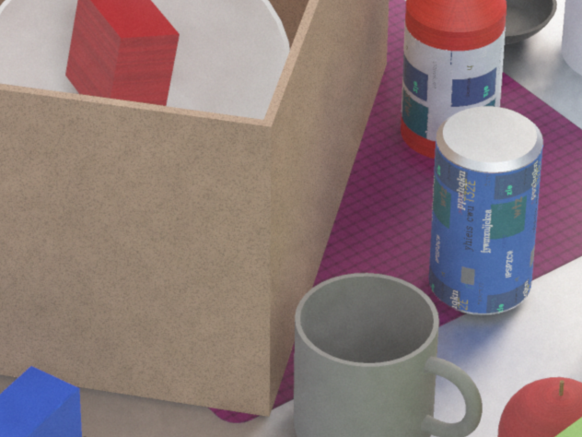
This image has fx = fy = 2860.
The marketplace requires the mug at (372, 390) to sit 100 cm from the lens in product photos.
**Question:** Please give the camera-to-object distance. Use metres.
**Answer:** 1.67 metres

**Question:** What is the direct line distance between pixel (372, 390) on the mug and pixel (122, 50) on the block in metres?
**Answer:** 0.27 metres

